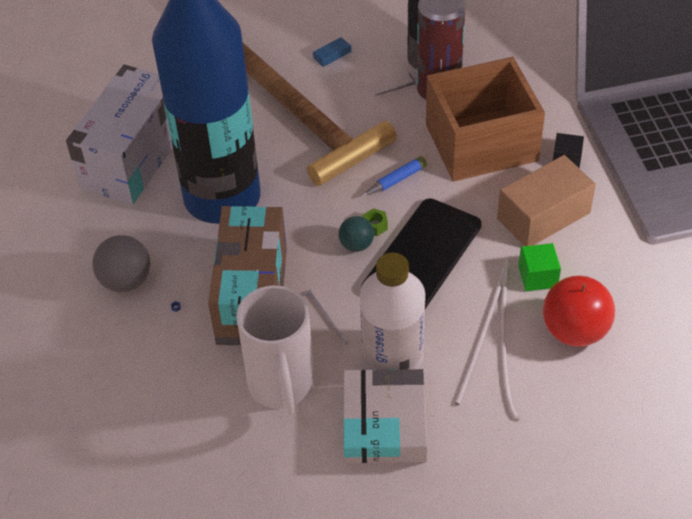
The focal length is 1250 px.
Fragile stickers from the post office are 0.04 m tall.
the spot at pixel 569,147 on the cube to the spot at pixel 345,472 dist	0.46 m.
